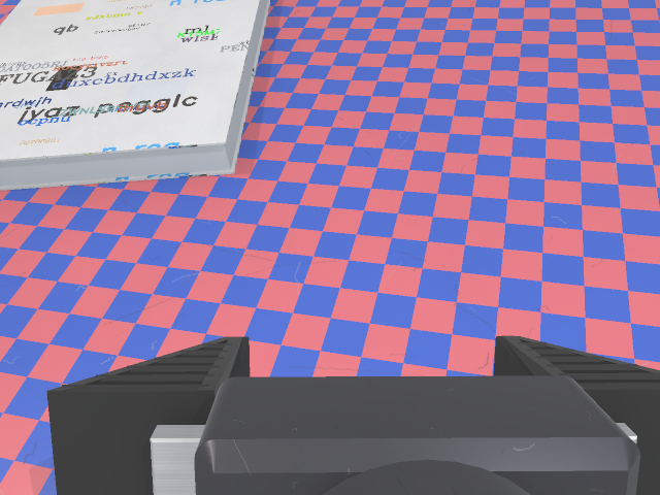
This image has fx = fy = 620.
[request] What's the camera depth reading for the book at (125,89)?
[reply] 12 in
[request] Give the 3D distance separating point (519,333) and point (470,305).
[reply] 0.7 in
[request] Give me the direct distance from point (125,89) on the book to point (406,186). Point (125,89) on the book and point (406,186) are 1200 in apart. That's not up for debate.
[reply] 1200 in can't be right. It looks like about 5.9 in.
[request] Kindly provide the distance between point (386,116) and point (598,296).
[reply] 5.2 in
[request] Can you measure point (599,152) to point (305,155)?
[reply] 4.9 in
